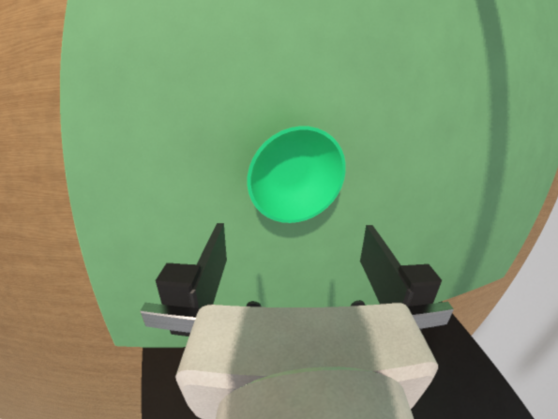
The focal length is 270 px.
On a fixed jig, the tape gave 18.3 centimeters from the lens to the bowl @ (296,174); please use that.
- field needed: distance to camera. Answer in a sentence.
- That's 18.3 centimeters.
